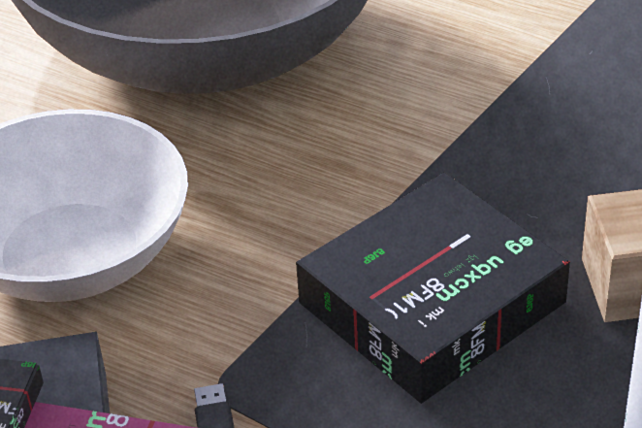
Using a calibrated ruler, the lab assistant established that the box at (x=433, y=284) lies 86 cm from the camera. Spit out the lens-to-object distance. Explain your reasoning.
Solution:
Distance ≈ 86.0 cm, as given
So the depth is 86.0 cm.
